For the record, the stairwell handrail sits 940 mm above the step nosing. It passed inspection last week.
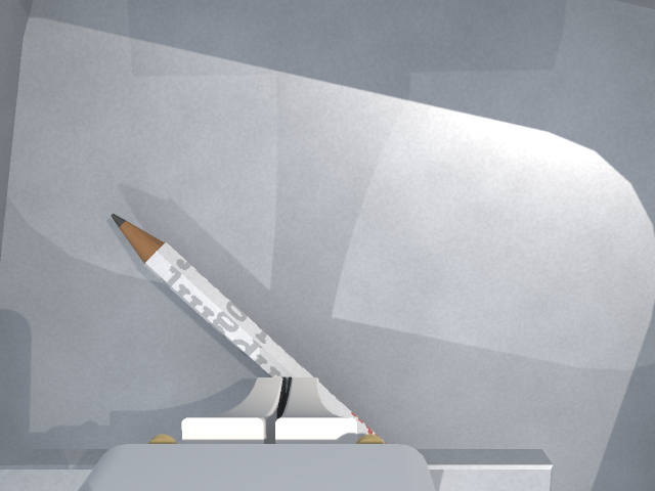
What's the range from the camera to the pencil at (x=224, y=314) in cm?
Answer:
14.1 cm
